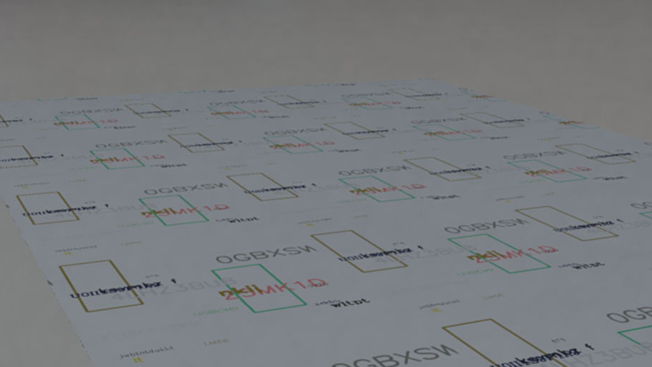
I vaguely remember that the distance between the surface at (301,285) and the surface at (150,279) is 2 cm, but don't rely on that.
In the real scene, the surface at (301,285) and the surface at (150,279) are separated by 3 cm, point to point.
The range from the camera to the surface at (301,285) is 19.7 cm.
